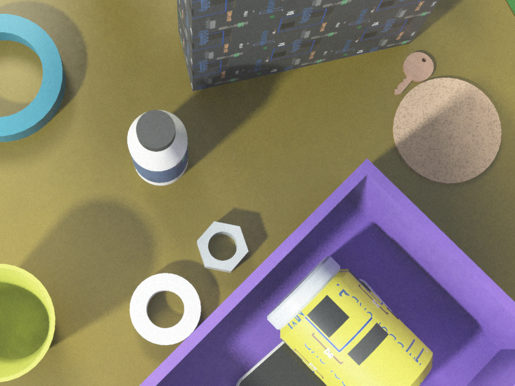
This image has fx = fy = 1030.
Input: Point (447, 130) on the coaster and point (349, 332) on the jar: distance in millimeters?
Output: 218 millimeters
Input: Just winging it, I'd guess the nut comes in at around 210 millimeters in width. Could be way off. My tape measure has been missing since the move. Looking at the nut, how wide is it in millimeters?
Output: Close to 38 millimeters.
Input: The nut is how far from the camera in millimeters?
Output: Looks like 867 millimeters.
